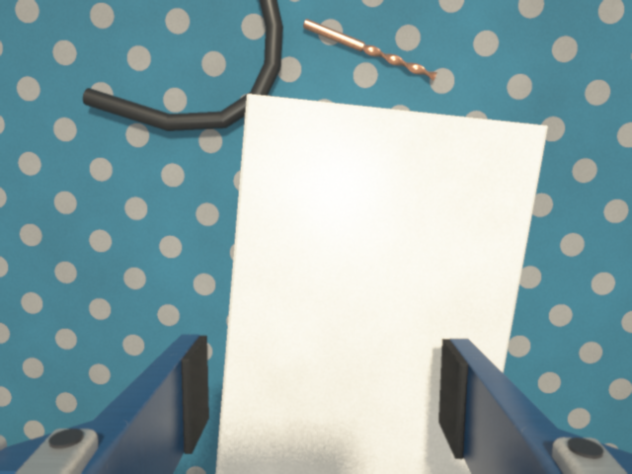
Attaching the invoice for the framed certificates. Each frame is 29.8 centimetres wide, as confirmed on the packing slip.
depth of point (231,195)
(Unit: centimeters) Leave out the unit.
18.5

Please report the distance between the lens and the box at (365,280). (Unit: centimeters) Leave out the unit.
12.7

